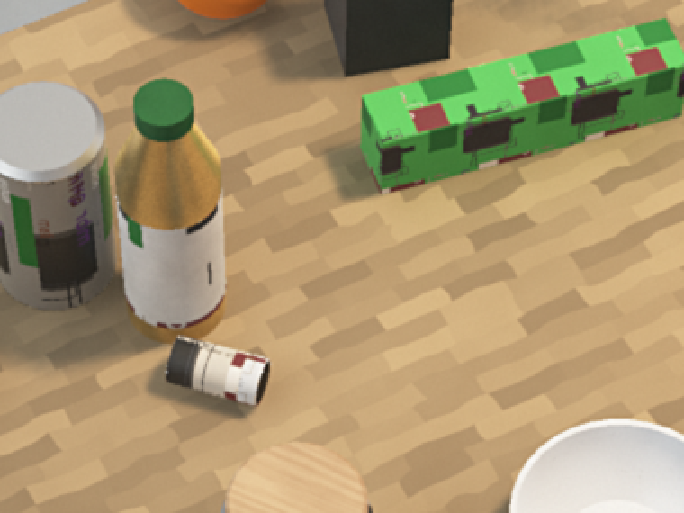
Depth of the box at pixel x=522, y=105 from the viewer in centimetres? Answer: 158 centimetres
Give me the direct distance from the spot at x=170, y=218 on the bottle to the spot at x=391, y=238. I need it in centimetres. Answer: 18 centimetres
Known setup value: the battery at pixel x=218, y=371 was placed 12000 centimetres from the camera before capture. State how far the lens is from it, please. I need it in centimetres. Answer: 12000 centimetres can't be right. It looks like about 150 centimetres.
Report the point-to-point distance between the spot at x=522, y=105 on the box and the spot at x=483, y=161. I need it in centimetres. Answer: 5 centimetres
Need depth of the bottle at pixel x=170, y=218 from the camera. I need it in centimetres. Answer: 145 centimetres
